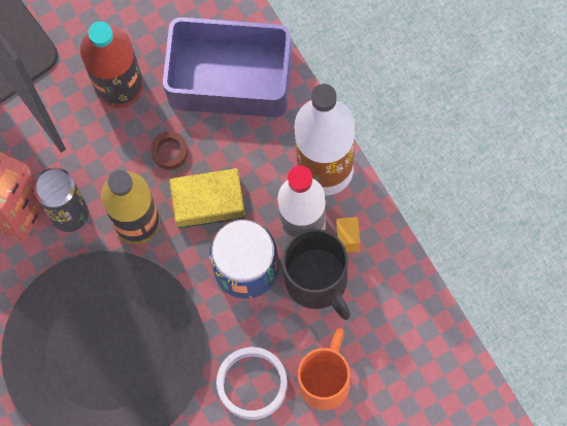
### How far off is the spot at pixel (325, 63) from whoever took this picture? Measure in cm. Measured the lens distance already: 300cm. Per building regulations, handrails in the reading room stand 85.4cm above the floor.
300 centimetres

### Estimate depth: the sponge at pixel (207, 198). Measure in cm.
220 centimetres

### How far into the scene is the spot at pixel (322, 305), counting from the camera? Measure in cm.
218 centimetres

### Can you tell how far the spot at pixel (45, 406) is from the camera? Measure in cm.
216 centimetres

